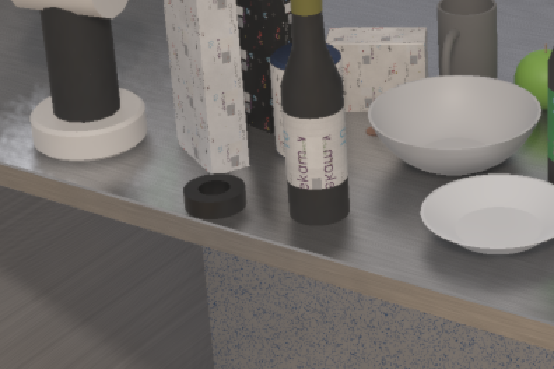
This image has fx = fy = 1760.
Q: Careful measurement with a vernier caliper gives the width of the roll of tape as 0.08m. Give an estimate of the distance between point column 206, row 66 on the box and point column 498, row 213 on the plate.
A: The vector from point column 206, row 66 on the box to point column 498, row 213 on the plate has a length of 0.43m.
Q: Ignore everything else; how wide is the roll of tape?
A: For the roll of tape, the width is 0.08m.
